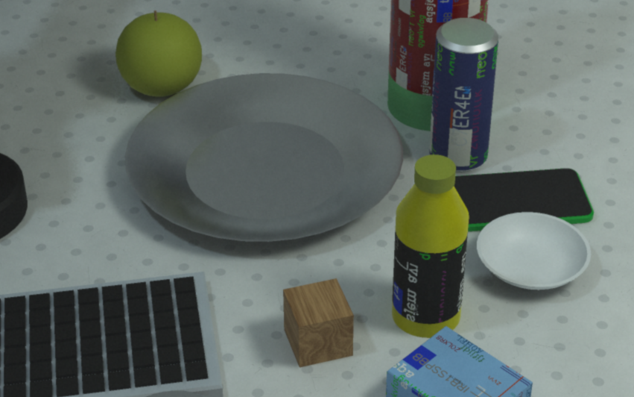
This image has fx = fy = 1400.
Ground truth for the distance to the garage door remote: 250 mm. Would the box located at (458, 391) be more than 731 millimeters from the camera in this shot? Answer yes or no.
yes

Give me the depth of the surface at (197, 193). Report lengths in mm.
1224

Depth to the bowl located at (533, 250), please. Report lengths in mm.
1164

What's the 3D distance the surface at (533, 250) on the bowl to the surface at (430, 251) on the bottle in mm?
162

